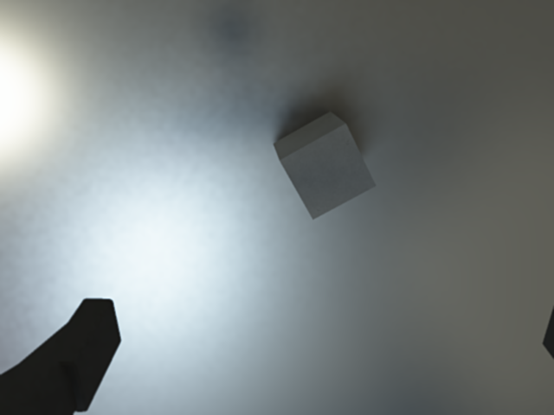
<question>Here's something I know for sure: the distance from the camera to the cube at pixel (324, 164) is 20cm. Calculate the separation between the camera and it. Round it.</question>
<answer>20cm</answer>
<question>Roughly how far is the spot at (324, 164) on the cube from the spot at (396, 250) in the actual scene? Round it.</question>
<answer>approx. 9cm</answer>
